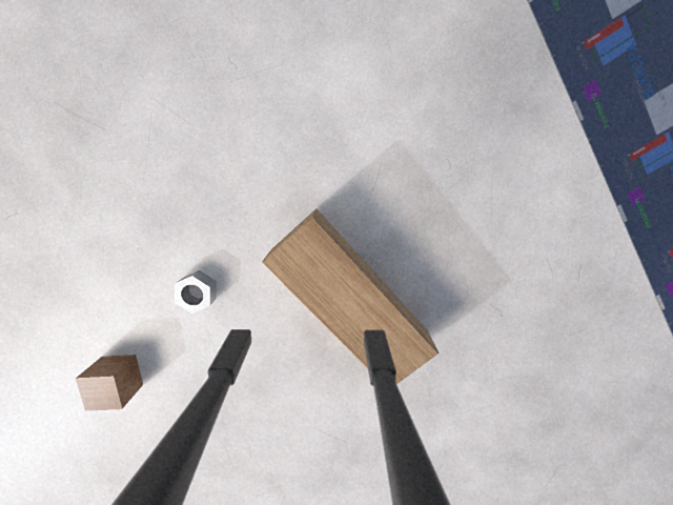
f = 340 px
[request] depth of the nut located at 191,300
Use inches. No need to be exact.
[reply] 13 inches.
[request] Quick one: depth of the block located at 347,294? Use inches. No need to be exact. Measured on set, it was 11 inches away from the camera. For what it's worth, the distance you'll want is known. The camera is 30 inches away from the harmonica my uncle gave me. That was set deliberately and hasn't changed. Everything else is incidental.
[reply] 11 inches.
